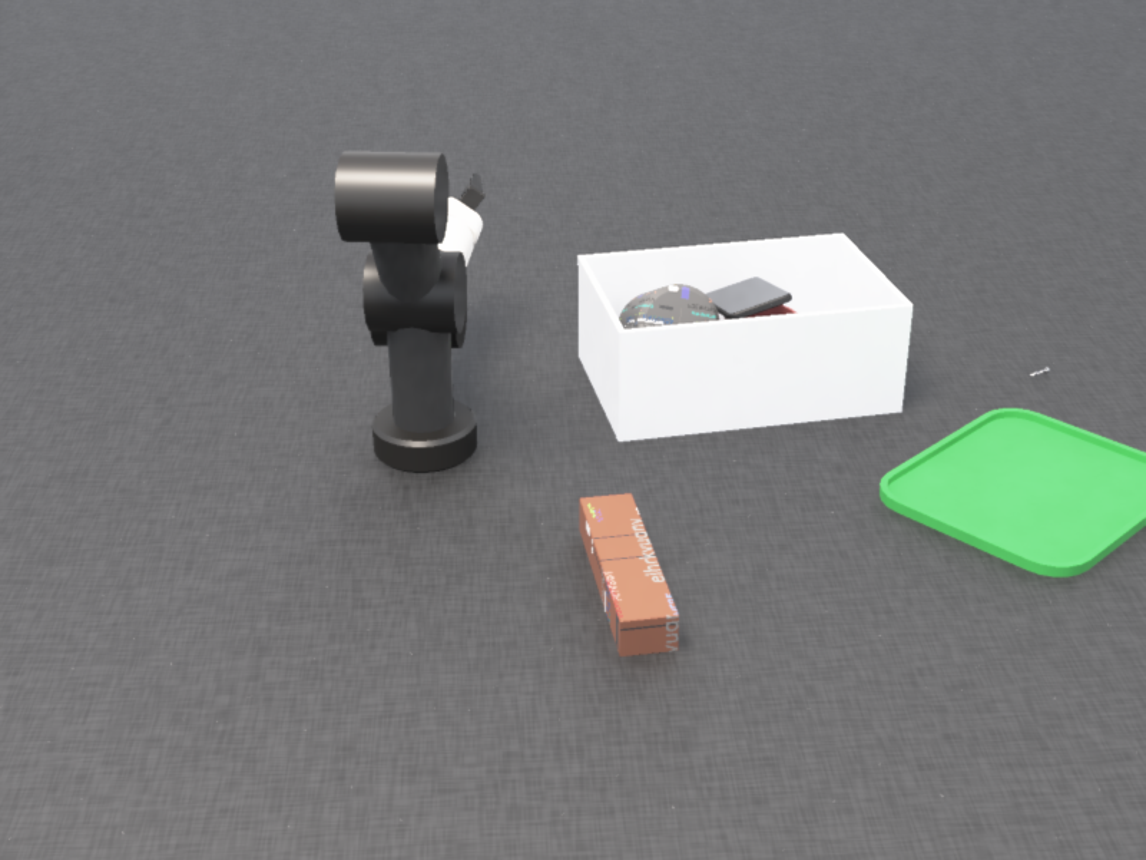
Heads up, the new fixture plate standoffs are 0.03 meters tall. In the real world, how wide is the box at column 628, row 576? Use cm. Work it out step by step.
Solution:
Depth ≈ 127.1 cm
Edges: (598, 584), (658, 564)
Apparent size = √((658 - 598)² + (584 - 564)²) = 63 px
Focal length ≈ 1530 px
Real size = depth · apparent size / focal length = 127.1 · 63 / 1530 = 5.2 cm
